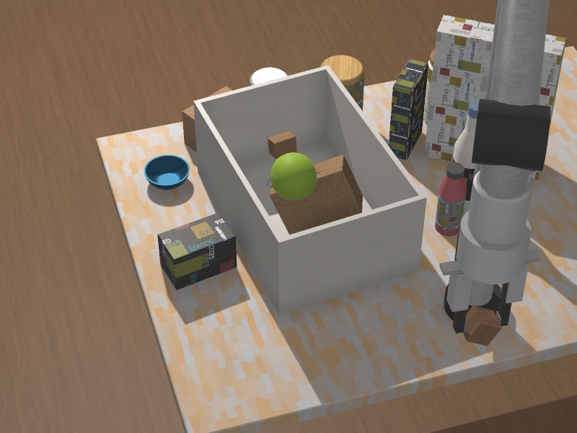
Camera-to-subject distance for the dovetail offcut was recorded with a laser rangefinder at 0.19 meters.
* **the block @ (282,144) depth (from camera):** 2.22 meters
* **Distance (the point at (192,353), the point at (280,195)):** 0.3 meters
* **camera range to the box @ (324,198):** 2.19 meters
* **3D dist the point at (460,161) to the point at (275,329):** 0.44 meters
